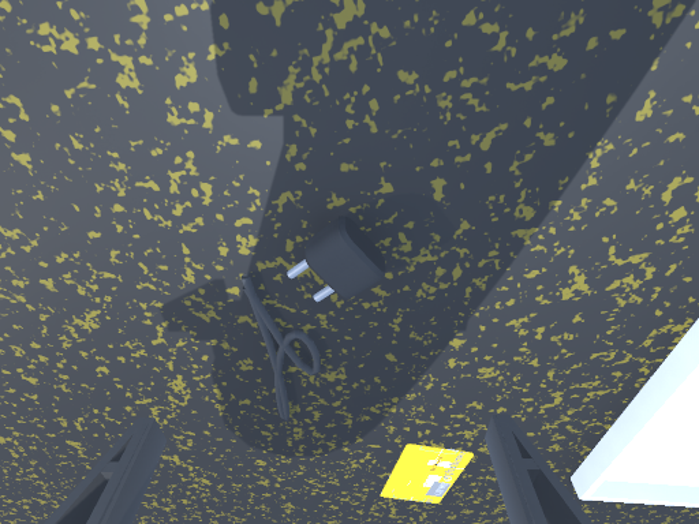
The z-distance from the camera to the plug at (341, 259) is 16.8 centimeters.
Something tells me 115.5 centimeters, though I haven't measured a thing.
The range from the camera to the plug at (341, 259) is 16.8 centimeters.
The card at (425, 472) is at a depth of 31.1 centimeters.
